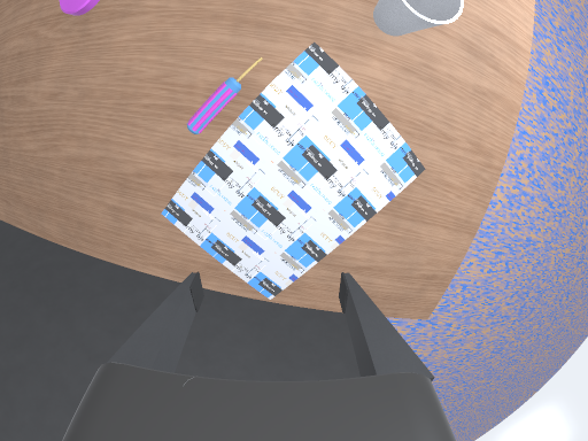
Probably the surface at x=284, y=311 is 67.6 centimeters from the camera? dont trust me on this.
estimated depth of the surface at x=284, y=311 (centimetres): 83.2
